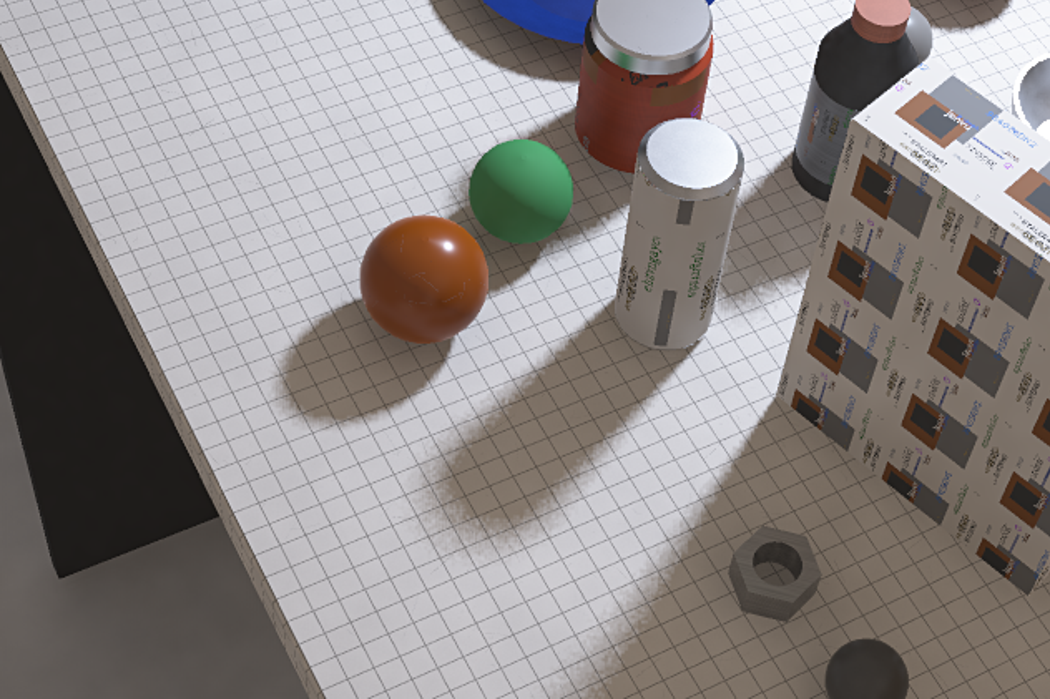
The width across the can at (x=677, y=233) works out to 52 millimetres.
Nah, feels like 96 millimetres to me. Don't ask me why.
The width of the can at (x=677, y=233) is 52 millimetres.
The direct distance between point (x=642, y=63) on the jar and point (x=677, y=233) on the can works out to 126 millimetres.
